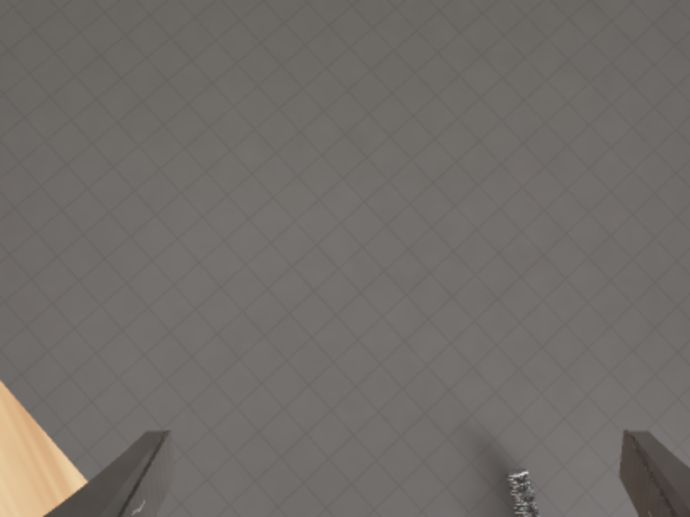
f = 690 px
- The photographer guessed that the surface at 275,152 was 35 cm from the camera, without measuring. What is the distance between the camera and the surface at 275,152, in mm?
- 262 mm
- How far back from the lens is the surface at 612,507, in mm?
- 248 mm
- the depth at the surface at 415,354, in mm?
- 255 mm
